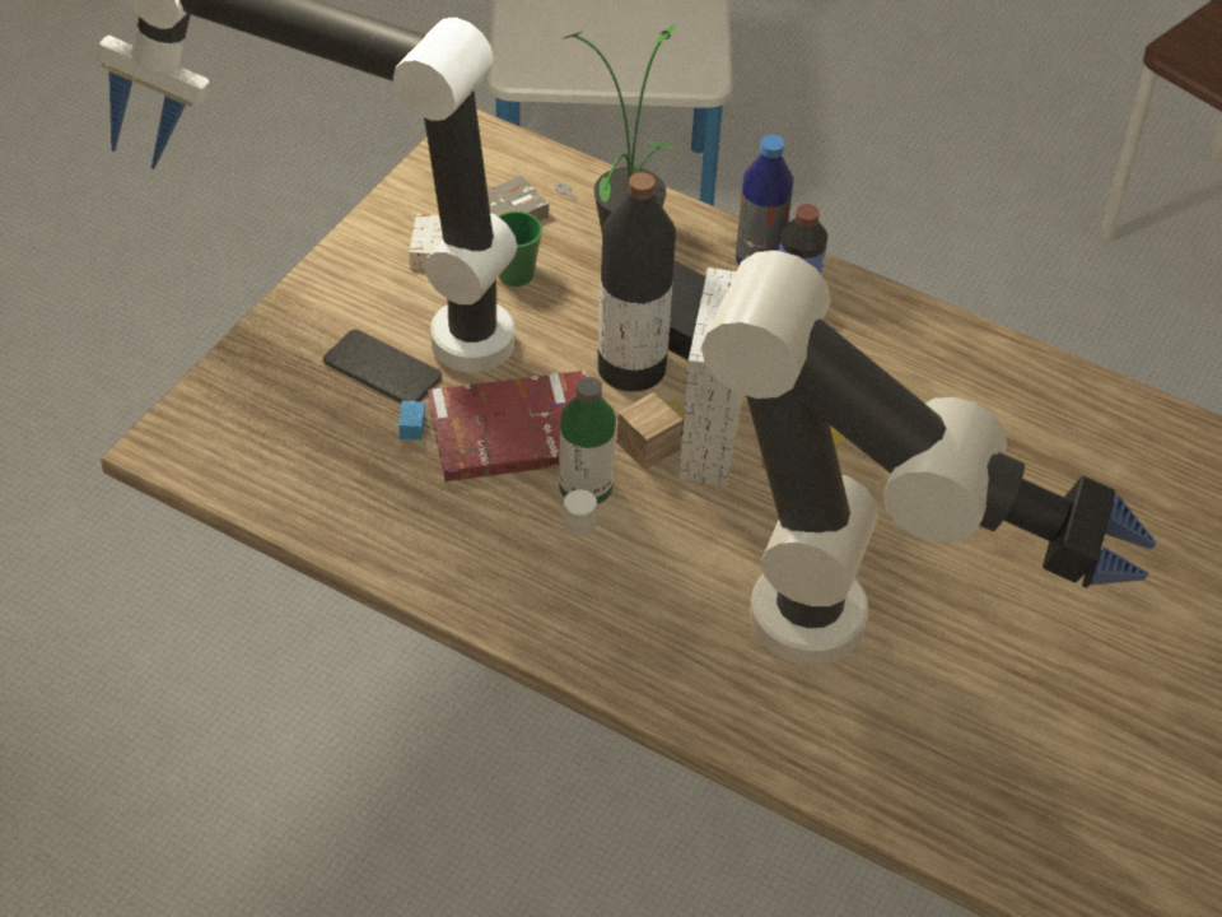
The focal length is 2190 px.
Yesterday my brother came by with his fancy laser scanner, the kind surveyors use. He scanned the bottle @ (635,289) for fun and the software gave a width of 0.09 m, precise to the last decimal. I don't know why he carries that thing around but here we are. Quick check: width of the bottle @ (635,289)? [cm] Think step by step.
Actual size ≈ 9.0 cm (your figure)
So the width is 9.0 cm.
